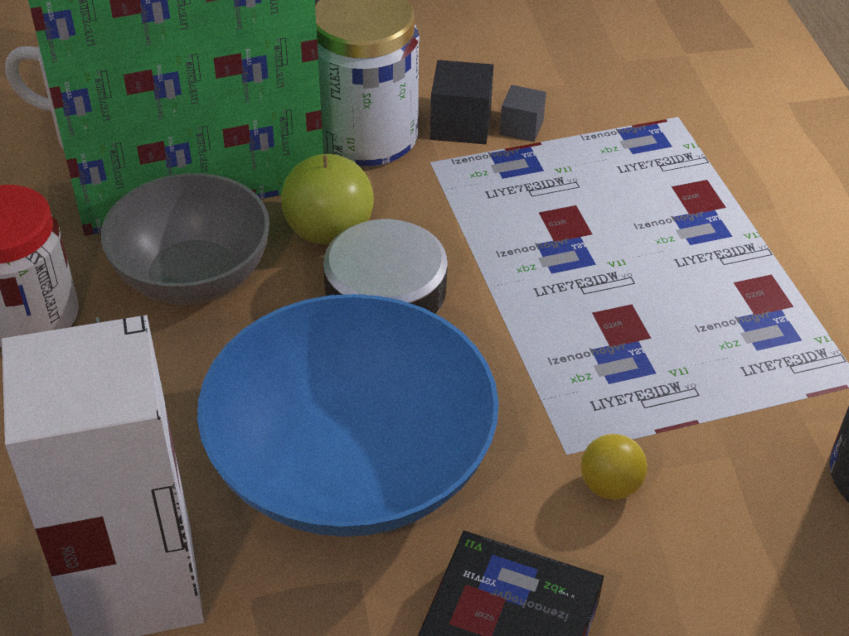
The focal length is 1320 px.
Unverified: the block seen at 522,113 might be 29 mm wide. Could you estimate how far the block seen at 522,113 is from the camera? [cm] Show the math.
True span ~ 3.3 cm
Edge pixels: (502, 108), (543, 117)
Span in pixels = sqrt((543 - 502)**2 + (117 - 108)**2) = 42 px
Depth = focal length * true span / span in pixels = 1320 * 3.3 / 42 = 103.7 cm
